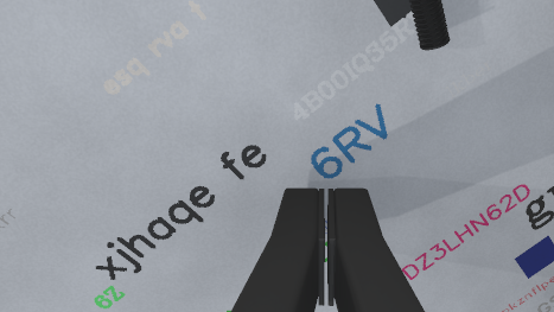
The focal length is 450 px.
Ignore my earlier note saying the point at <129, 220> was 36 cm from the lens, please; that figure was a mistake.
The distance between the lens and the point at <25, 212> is 13 cm.
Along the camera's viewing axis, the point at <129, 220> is 13 cm out.
